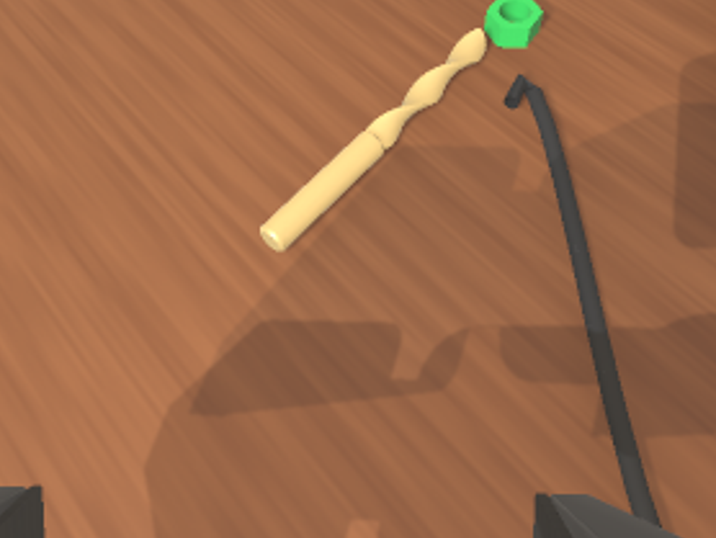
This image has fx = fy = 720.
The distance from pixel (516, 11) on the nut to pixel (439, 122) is 4.3 cm.
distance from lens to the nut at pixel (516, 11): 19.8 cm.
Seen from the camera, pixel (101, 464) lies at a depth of 14.1 cm.
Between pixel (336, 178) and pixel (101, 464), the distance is 7.9 cm.
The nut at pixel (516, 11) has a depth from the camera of 19.8 cm.
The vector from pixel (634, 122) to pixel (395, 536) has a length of 11.6 cm.
